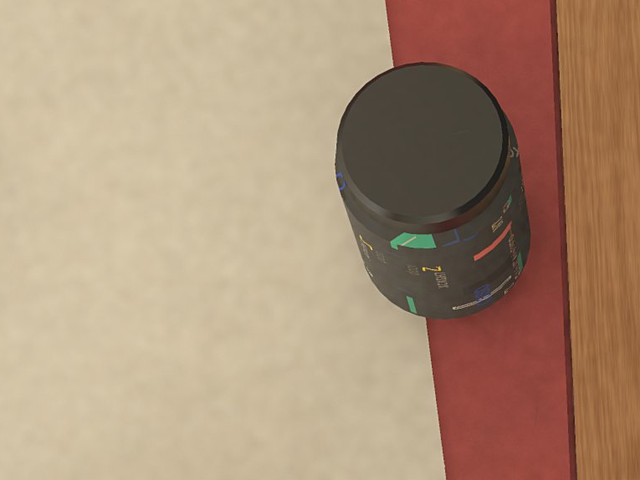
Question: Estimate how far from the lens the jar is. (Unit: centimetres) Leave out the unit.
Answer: 95.8

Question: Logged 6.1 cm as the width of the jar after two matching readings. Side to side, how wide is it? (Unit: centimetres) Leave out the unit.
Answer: 6.1

